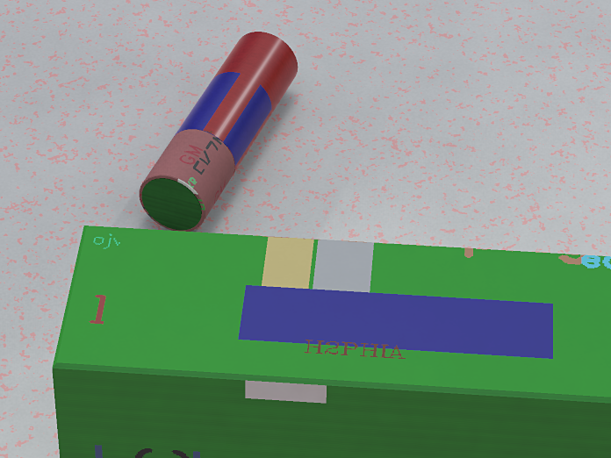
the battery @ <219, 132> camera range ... 61.2 centimetres
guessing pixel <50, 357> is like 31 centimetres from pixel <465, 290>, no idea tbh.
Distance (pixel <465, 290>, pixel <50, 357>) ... 14.3 centimetres
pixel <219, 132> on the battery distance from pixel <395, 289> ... 15.4 centimetres
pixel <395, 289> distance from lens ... 46.8 centimetres
